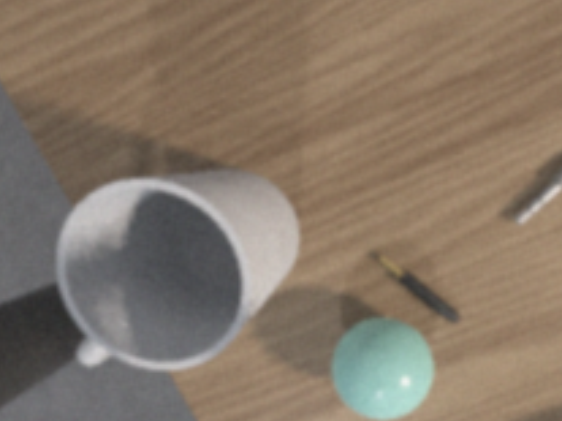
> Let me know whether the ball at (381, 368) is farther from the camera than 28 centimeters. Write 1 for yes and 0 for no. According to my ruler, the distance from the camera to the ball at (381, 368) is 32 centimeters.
1.
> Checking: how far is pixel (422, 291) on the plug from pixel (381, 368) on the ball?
7.4 centimeters.
